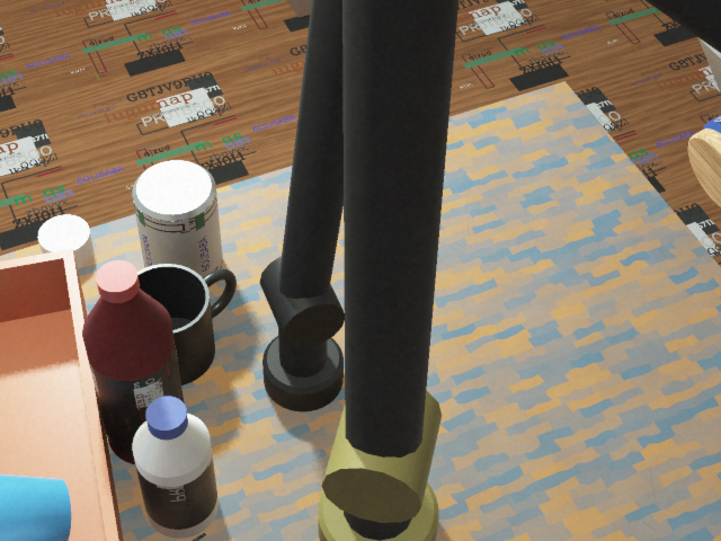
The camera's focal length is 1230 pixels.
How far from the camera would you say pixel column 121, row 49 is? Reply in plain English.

Along the camera's viewing axis, pixel column 121, row 49 is 2320 mm out.

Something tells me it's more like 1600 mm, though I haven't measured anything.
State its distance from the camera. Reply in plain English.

Measured from the camera, pixel column 121, row 49 is 2320 mm away.

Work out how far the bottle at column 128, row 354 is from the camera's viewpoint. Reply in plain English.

The distance from the camera to the bottle at column 128, row 354 is 917 mm.

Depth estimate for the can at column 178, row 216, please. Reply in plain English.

The camera is separated from the can at column 178, row 216 by 1067 mm.

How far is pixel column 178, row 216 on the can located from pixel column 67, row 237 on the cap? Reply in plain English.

The Euclidean distance from pixel column 178, row 216 on the can to pixel column 67, row 237 on the cap measures 148 mm.

